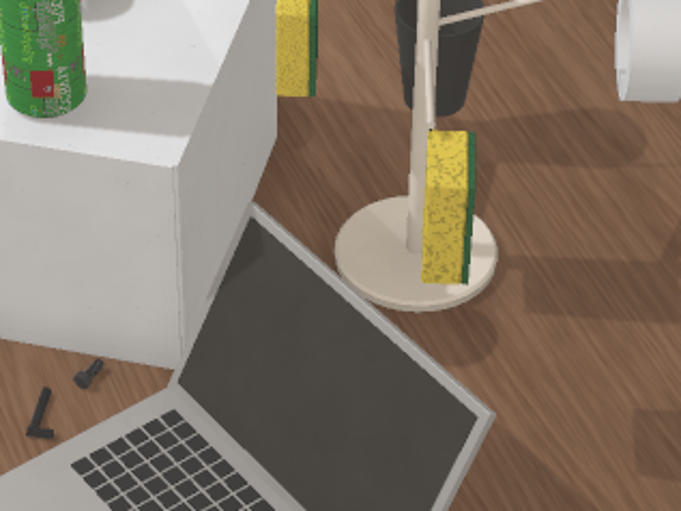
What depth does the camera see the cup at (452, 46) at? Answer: Approximately 217 centimeters.
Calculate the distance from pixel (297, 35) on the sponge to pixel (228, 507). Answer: Straight line: 41 centimeters.
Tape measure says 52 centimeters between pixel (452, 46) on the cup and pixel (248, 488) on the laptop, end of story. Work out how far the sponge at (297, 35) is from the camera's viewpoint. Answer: That's 199 centimeters.
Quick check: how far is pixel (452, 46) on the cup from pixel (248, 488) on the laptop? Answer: 52 centimeters
